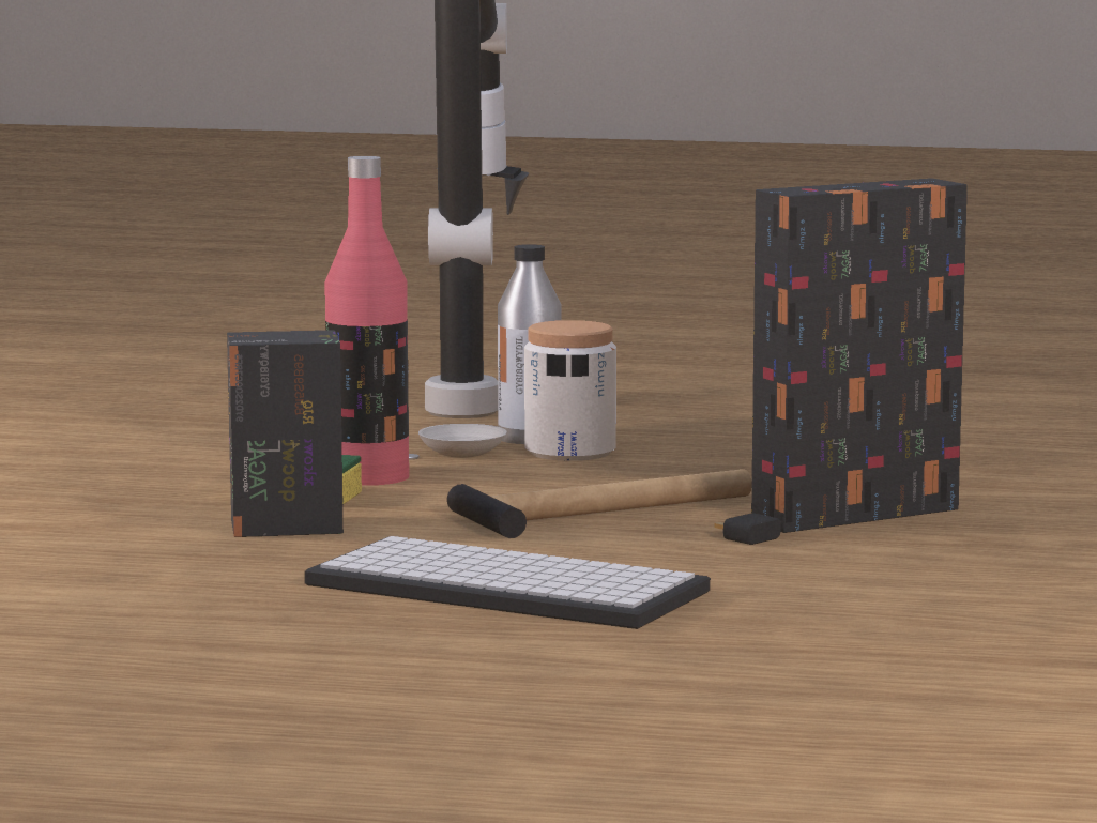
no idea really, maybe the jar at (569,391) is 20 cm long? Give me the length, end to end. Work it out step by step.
Distance from the camera ≈ 293.3 cm
Opposite edges: (570, 320), (570, 460)
Apparent size = 460 − 320 = 140 px
Focal length ≈ 3030 px
Real size = distance from the camera × apparent size / focal length = 293.3 × 140 / 3030 = 13.6 cm
